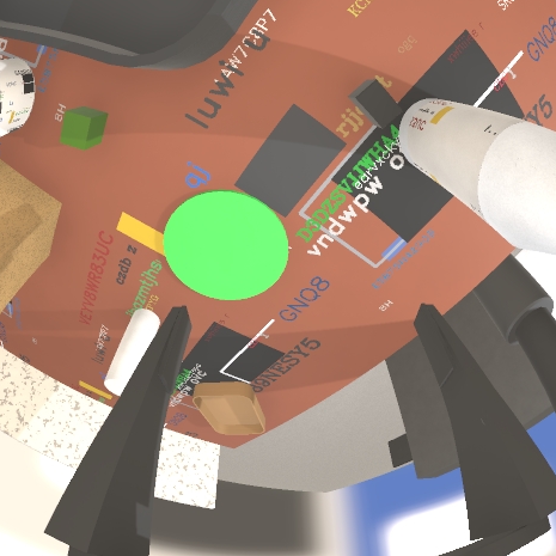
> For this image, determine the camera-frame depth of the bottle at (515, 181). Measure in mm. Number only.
78
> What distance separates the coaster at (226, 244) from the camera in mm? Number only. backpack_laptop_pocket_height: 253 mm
227
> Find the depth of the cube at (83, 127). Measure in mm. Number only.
144
